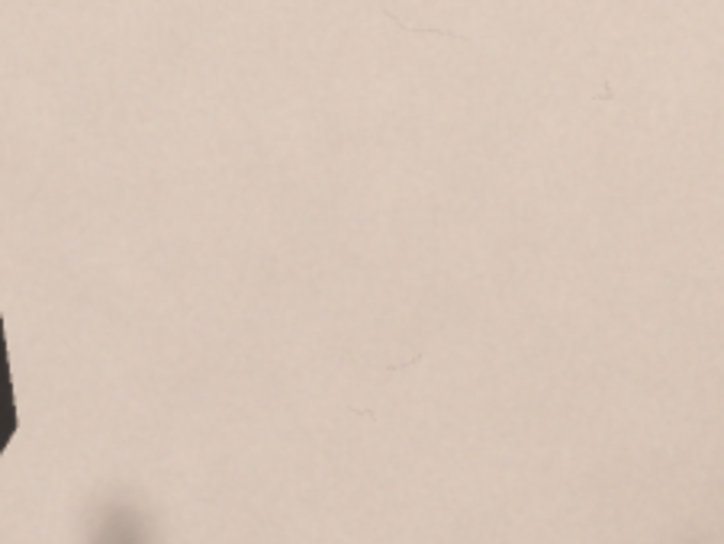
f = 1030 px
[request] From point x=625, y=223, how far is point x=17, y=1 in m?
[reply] 0.12 m
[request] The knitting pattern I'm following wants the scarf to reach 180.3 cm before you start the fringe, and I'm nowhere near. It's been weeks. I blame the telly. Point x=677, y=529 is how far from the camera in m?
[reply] 0.229 m
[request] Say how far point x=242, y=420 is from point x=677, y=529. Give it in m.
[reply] 0.1 m
